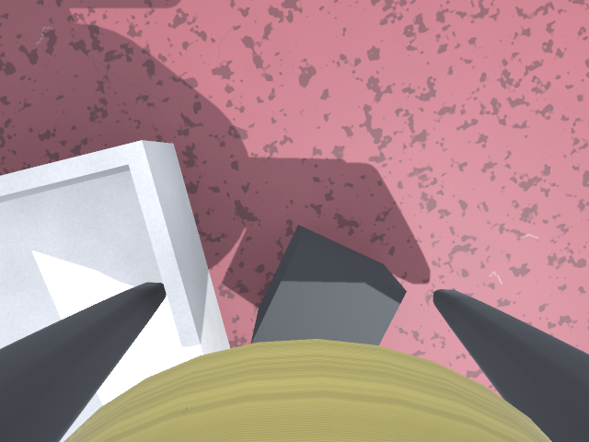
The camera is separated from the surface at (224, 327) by 166 mm.
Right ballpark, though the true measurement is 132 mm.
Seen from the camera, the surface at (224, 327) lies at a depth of 132 mm.
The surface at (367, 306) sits 104 mm from the camera.
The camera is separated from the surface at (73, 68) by 122 mm.
